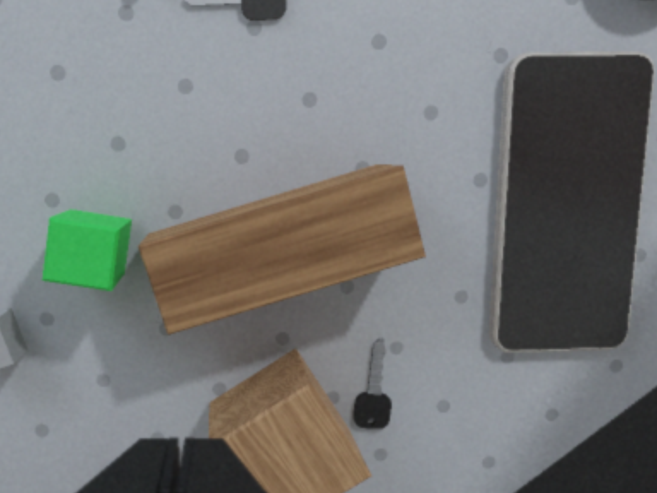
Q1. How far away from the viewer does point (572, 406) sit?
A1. 36.1 cm

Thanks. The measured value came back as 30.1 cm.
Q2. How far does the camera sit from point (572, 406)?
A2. 30.1 cm

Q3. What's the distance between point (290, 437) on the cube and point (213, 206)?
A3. 9.8 cm

